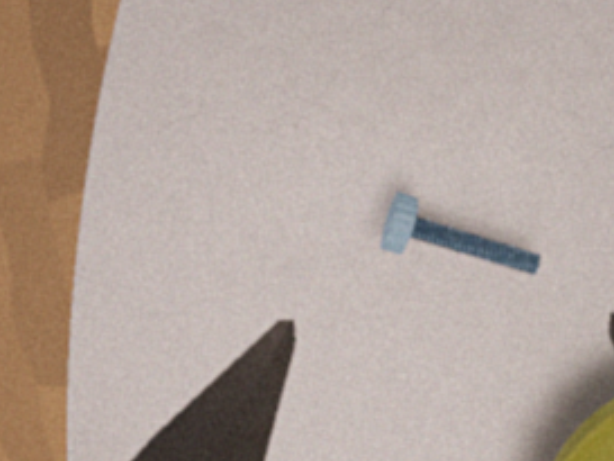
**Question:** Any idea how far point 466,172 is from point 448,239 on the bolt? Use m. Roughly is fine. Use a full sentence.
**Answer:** The straight-line distance between point 448,239 on the bolt and point 466,172 is 0.03 m.

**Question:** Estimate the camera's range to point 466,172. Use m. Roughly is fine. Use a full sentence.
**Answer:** The camera sees point 466,172 at a depth of 0.24 m.

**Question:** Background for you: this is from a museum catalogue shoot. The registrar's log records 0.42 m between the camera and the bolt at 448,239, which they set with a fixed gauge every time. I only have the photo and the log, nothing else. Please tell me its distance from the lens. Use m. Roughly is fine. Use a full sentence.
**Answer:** The depth of the bolt at 448,239 is 0.42 m.

